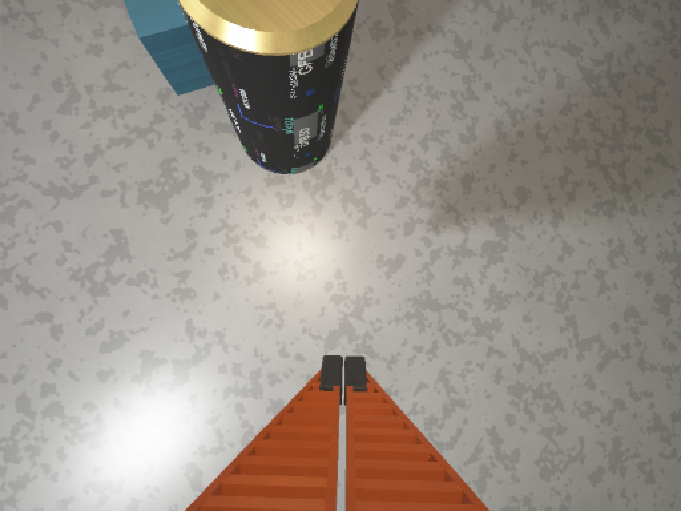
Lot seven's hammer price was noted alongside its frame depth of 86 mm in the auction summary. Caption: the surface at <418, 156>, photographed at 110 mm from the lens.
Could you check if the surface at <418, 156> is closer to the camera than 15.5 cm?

Yep

